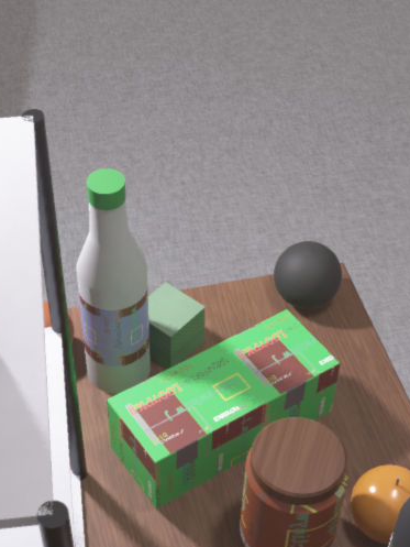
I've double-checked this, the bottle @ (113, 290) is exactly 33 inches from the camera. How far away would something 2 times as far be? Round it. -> 66 inches
